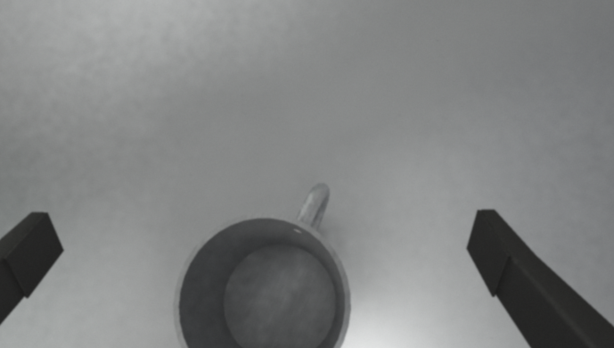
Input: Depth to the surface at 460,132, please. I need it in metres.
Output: 0.341 metres
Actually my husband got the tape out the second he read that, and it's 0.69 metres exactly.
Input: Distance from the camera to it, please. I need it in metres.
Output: 0.69 metres
